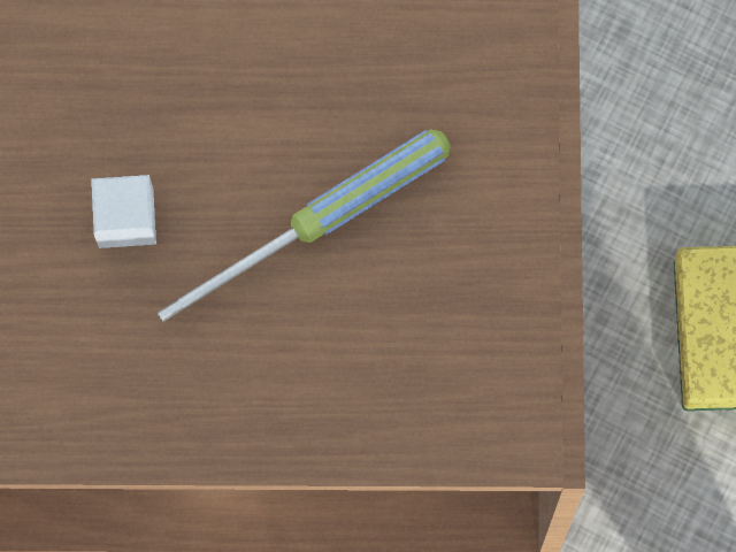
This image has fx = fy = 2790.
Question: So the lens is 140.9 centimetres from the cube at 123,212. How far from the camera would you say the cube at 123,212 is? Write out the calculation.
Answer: Depth ≈ 140.9 cm, as given
So the depth is 140.9 cm.
